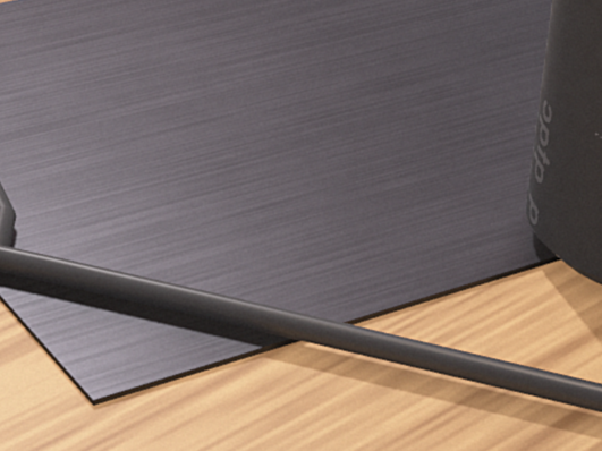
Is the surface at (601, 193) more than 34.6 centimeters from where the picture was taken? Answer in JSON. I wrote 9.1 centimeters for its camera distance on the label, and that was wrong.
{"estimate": true}
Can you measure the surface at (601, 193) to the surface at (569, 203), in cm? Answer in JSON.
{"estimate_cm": 1.2}
